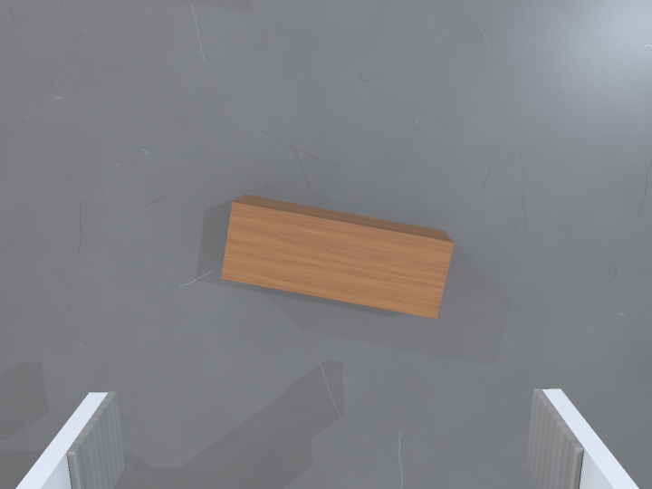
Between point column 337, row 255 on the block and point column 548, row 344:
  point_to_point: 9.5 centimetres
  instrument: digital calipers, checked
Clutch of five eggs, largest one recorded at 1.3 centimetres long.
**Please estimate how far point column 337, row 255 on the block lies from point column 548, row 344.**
9.5 centimetres.

